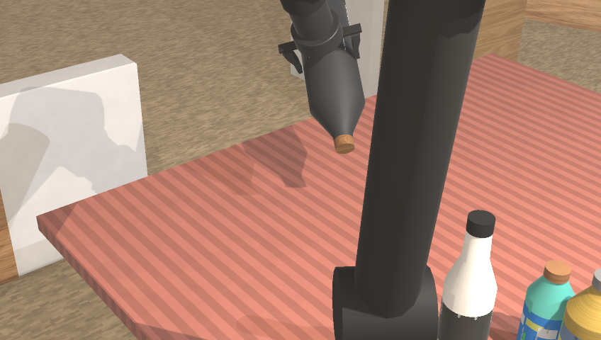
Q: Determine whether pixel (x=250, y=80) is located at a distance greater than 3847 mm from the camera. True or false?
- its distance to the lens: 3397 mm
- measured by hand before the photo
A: false
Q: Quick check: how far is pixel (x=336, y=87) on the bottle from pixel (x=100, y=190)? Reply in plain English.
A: It comes to 1266 mm.
